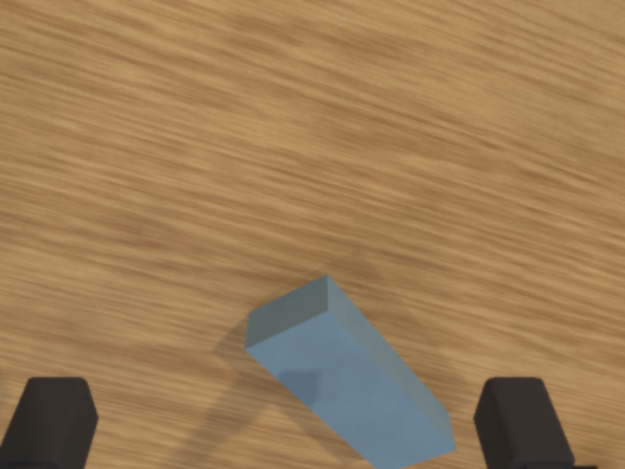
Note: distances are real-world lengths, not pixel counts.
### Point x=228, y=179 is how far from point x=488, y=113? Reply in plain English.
Close to 7 cm.

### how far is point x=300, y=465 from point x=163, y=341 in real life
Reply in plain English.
~9.1 cm

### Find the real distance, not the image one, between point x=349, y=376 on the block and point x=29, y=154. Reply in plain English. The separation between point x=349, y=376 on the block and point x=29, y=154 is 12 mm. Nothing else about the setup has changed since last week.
About 11.5 cm, going by the photo. Is 12 mm a typo?

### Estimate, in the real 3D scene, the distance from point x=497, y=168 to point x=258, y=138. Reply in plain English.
Around 6.4 cm.

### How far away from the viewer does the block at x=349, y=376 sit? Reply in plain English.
19.3 cm.

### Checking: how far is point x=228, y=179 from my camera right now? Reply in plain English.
About 16.6 cm from the camera.

